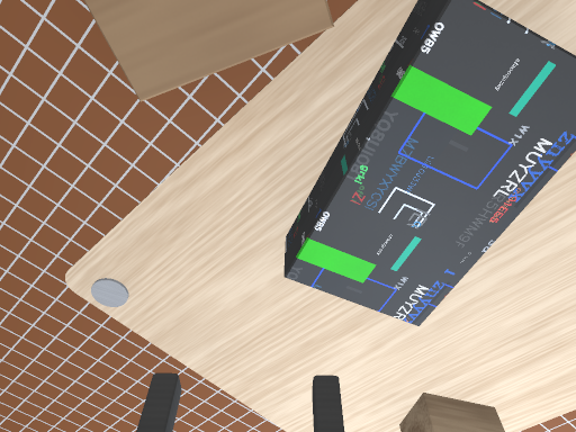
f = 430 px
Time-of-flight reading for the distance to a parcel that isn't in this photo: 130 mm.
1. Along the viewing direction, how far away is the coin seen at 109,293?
243 mm
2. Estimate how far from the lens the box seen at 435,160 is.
161 mm
